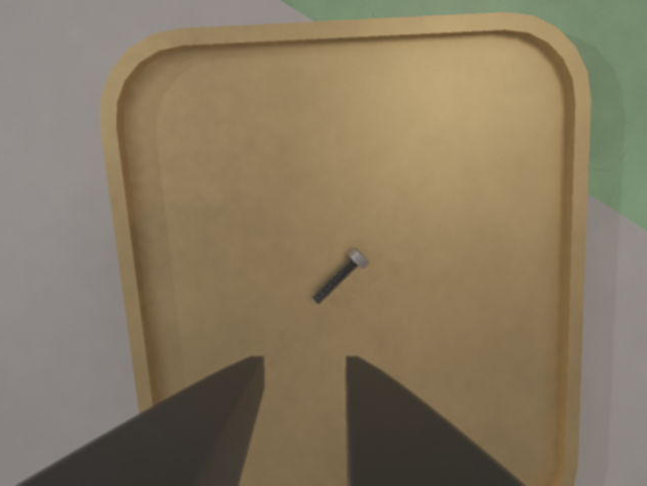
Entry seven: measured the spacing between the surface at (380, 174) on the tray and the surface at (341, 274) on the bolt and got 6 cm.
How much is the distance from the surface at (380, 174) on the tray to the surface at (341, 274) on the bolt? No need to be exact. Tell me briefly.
6 cm
